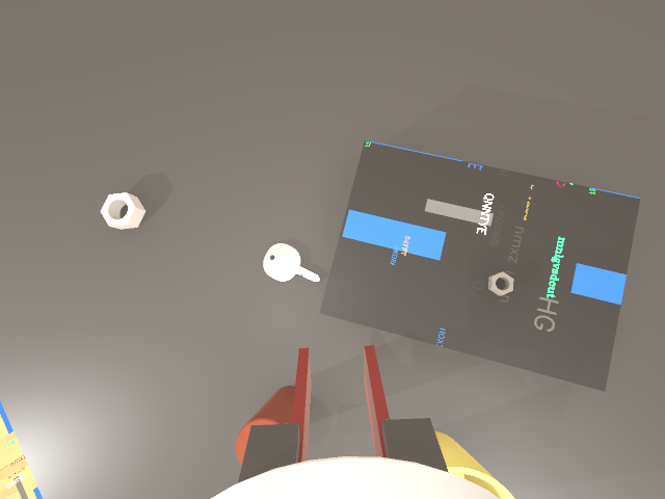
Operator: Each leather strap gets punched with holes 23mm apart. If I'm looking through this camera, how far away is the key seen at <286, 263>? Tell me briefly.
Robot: The distance from the camera to the key seen at <286, 263> is 277mm.
